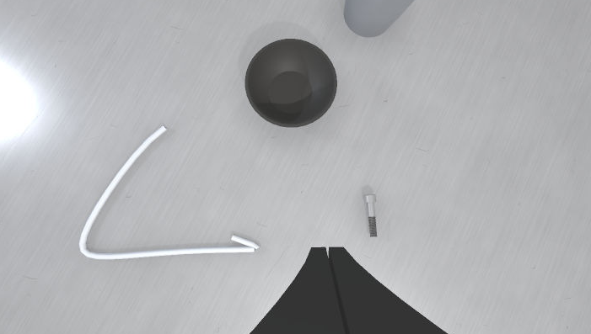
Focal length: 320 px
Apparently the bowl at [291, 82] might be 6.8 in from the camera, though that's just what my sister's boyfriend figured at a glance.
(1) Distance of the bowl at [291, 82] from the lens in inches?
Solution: 13.8 in
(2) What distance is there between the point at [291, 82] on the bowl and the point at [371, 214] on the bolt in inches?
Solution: 6.5 in
